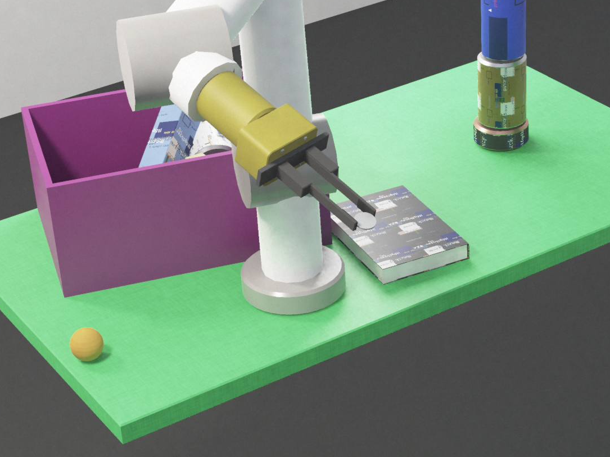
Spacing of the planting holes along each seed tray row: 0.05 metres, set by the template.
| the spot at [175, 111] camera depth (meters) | 2.29 |
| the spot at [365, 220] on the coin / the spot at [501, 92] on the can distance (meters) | 0.78 |
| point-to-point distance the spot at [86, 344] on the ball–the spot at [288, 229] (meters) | 0.3 |
